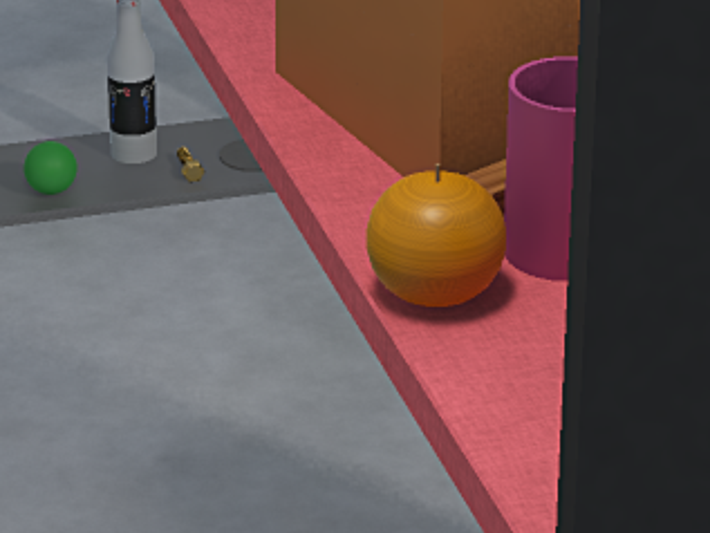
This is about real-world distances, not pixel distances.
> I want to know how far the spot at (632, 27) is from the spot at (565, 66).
Around 43.7 centimetres
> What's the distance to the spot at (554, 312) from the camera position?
Around 149.6 centimetres
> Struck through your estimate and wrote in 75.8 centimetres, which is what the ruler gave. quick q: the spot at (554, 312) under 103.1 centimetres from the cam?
Yes
